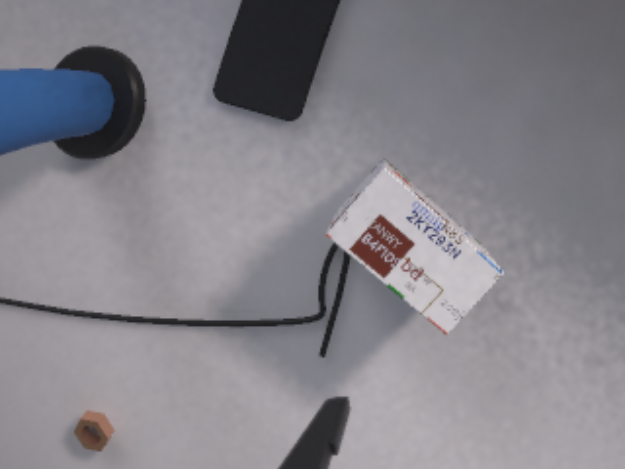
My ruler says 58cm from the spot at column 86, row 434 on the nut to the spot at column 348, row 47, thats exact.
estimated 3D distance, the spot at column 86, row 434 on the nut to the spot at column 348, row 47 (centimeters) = 58
